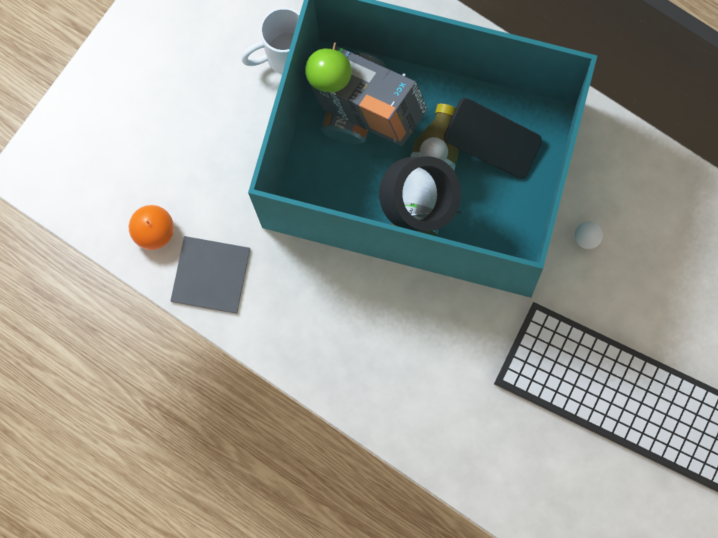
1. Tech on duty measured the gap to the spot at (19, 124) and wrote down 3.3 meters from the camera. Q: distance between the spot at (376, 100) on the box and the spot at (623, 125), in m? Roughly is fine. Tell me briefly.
Straight line: 0.4 meters.
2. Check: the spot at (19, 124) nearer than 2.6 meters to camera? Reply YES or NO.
NO
